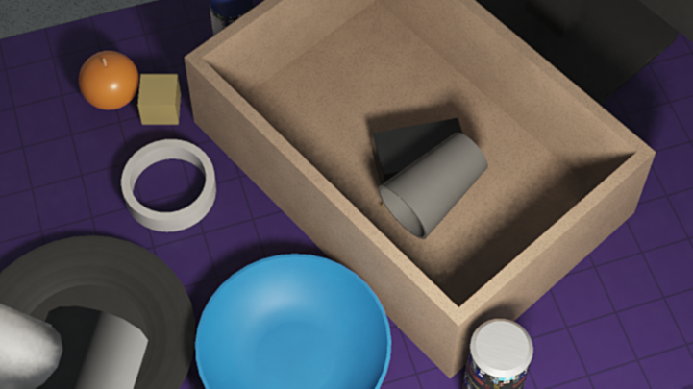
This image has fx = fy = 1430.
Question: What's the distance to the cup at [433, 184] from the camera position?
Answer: 1.36m

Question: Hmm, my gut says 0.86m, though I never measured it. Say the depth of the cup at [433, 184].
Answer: 1.36m

